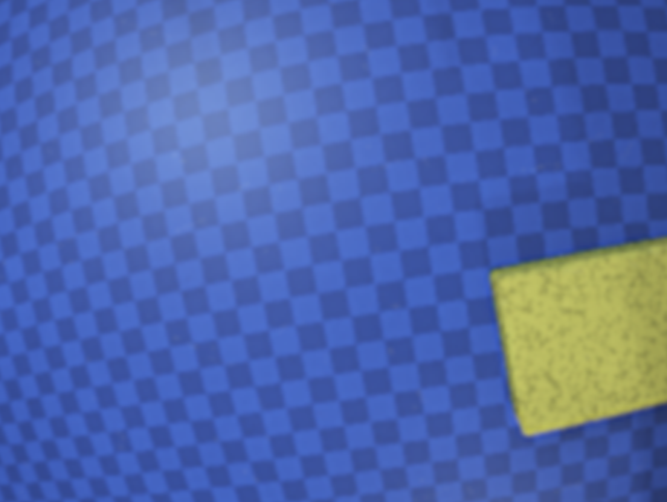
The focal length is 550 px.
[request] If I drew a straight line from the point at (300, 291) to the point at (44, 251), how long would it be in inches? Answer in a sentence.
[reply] The vector from the point at (300, 291) to the point at (44, 251) has a length of 5.5 in.
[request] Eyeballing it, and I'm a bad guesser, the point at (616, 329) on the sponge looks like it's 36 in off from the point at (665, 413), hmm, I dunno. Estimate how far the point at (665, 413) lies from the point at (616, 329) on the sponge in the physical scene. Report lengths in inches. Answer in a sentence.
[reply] In the real scene, the point at (616, 329) on the sponge and the point at (665, 413) are separated by 2.9 in, point to point.
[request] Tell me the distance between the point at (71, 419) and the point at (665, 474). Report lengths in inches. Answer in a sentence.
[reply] The direct distance between the point at (71, 419) and the point at (665, 474) works out to 12.8 in.
